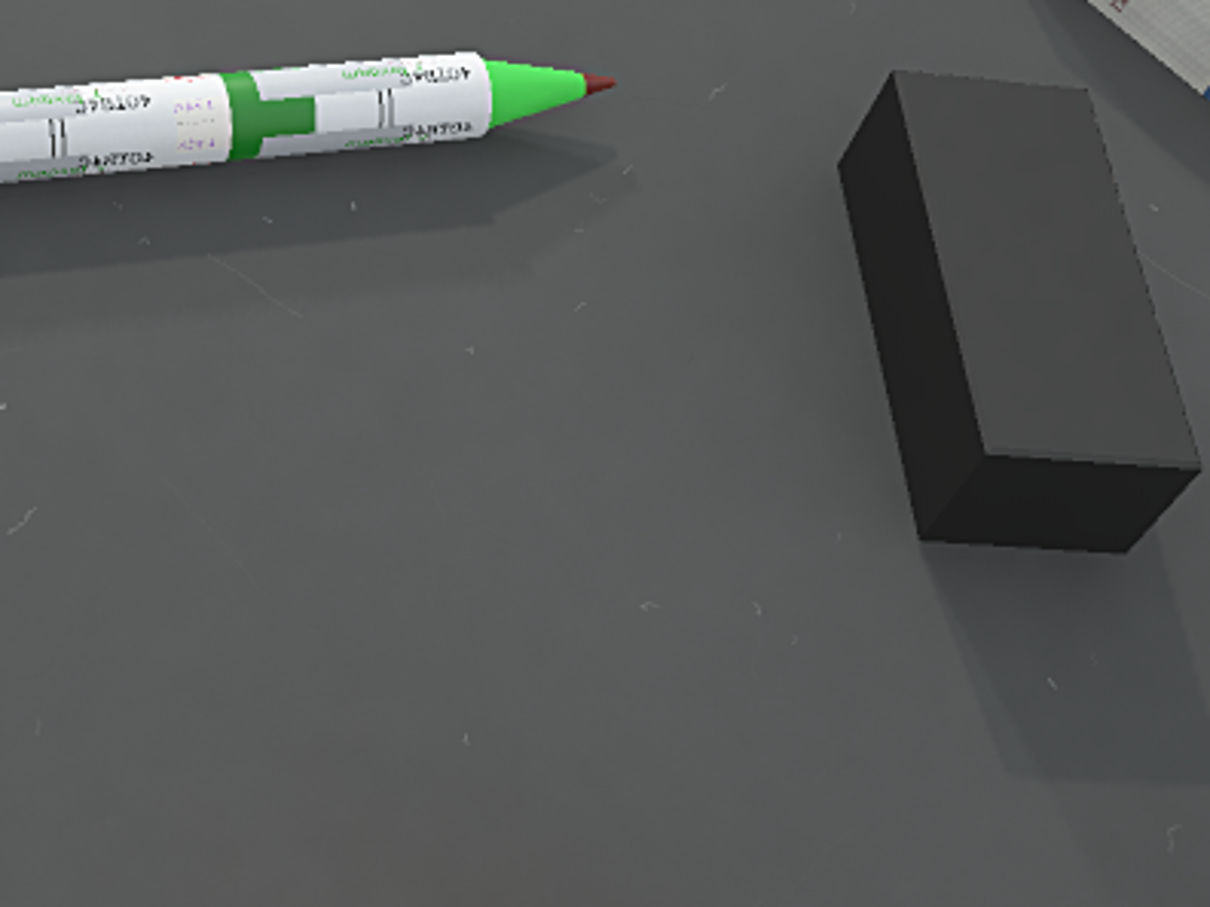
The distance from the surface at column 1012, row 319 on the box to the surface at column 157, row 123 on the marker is 5.3 inches.
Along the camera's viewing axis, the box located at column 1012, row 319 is 15 inches out.
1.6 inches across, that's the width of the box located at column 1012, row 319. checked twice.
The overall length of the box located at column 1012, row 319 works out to 3 inches.
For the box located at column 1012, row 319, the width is 1.6 inches.
